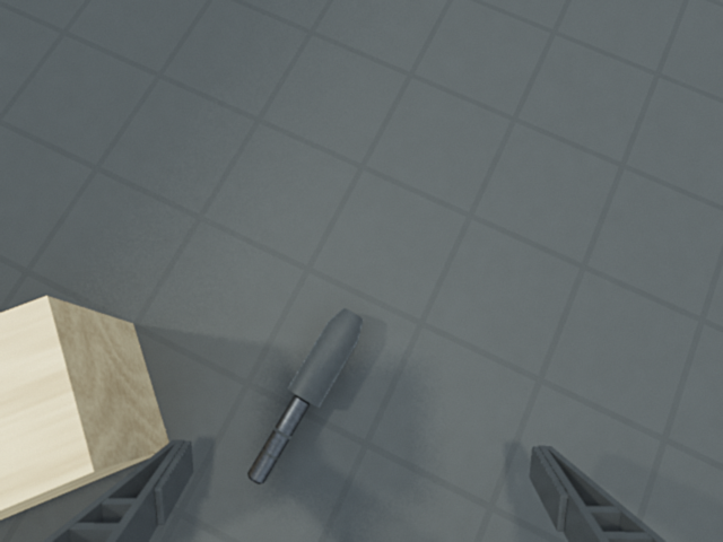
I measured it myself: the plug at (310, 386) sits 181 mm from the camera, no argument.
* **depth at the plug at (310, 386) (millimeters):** 181
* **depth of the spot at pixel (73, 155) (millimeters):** 217
